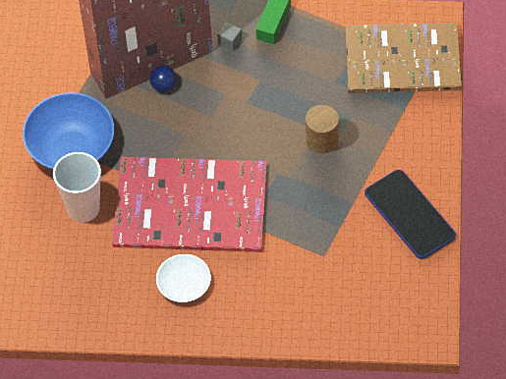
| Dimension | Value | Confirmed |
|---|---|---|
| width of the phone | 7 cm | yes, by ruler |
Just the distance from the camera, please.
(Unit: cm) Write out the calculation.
Physical span ≈ 7.0 cm (as stated)
Opposite edges: (392, 228), (427, 199)
Span in pixels = √((427 − 392)² + (228 − 199)²) = 45 px
Focal length ≈ 2330 px
Depth = focal length × physical span / span in pixels = 2330 × 7.0 / 45 = 362.4 cm
